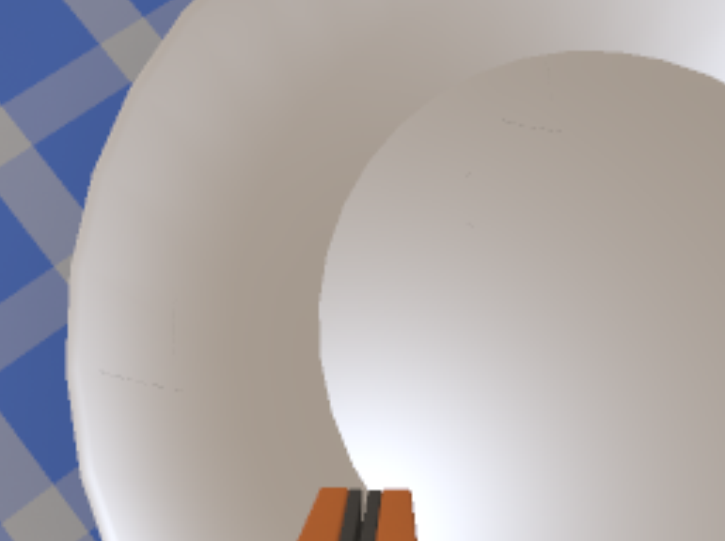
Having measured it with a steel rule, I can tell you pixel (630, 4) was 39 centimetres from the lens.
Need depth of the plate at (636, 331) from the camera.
The depth is 36.3 centimetres.

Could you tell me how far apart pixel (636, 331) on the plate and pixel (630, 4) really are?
Straight line: 11.4 centimetres.

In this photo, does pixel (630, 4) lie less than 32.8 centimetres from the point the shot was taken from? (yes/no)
No

